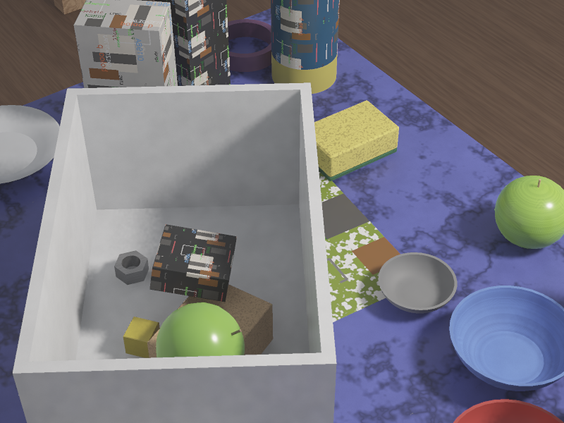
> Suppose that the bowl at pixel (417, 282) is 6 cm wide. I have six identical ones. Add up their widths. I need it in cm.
36 cm.
